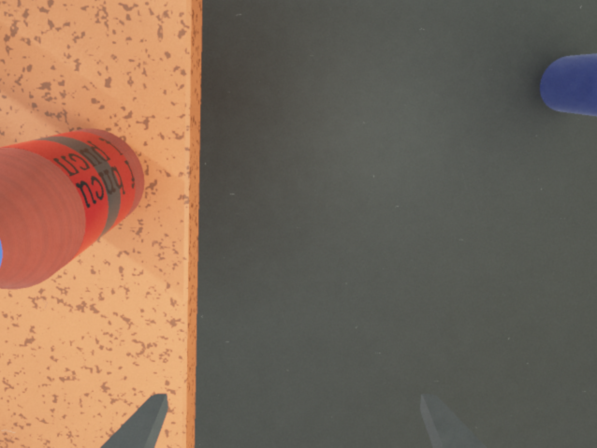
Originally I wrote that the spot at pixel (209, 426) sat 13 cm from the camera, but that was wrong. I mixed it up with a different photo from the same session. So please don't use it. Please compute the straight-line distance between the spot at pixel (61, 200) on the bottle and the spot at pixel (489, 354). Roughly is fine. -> around 96 cm
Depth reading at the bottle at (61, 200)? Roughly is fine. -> around 17 cm
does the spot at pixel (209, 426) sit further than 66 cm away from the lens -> yes
